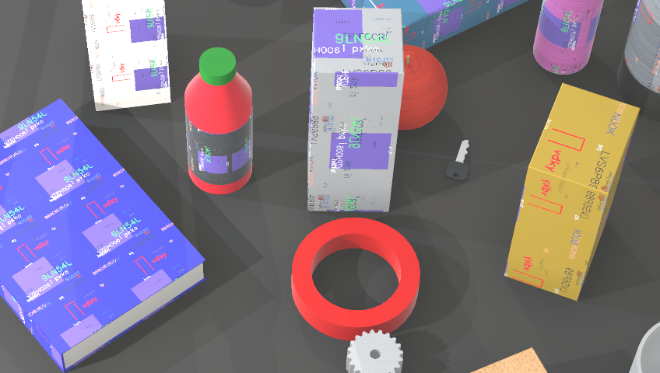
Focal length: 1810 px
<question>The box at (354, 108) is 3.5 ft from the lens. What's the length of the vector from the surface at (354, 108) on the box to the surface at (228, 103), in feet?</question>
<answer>0.3 ft</answer>
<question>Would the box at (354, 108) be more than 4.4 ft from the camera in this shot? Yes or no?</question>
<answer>No</answer>
